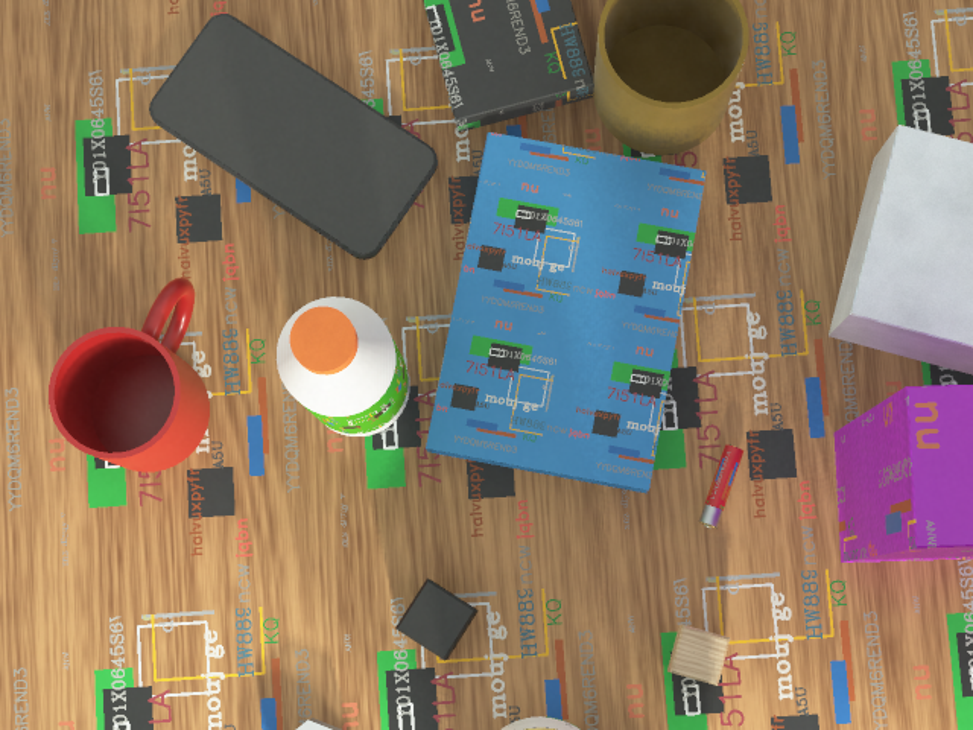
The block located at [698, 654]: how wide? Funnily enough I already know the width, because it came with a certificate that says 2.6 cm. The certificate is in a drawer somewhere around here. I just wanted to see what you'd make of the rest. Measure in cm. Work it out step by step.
Actual span ≈ 2.6 cm (from the question)
Answer: 2.6 cm
